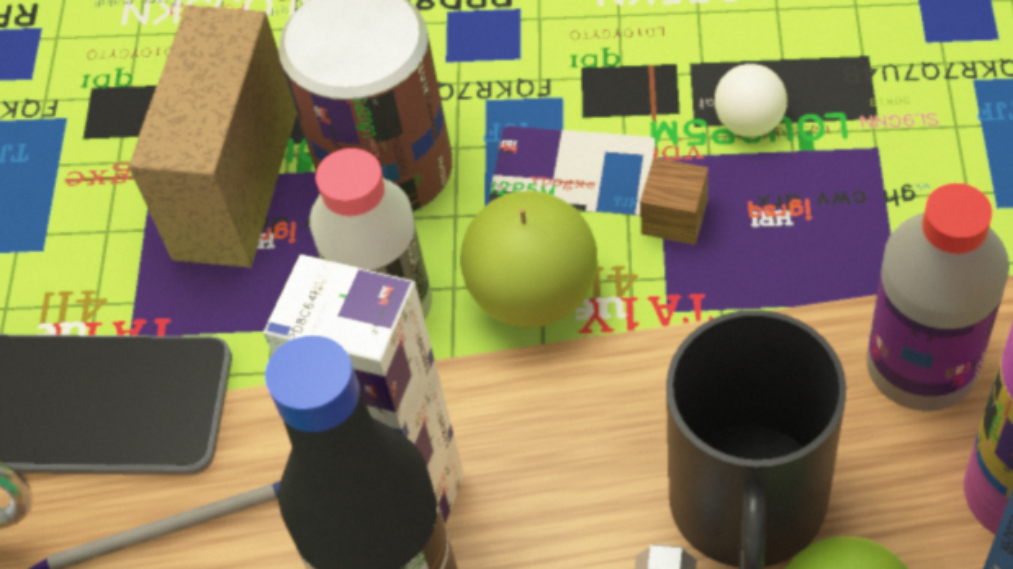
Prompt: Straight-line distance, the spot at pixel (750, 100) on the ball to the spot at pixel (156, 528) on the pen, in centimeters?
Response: The straight-line distance between the spot at pixel (750, 100) on the ball and the spot at pixel (156, 528) on the pen is 37.7 cm.

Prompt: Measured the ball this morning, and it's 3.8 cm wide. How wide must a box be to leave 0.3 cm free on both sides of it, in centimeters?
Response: That comes to 4.4 cm.

